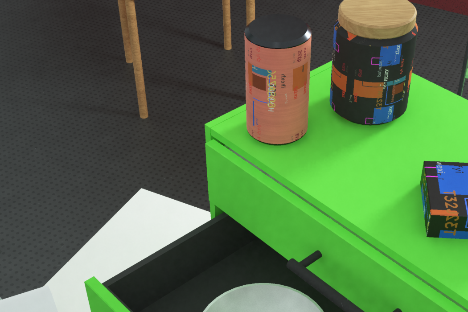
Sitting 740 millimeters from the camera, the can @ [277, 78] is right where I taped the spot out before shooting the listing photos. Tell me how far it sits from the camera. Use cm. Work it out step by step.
Distance ≈ 74.0 cm, as given
So the depth is 74.0 cm.
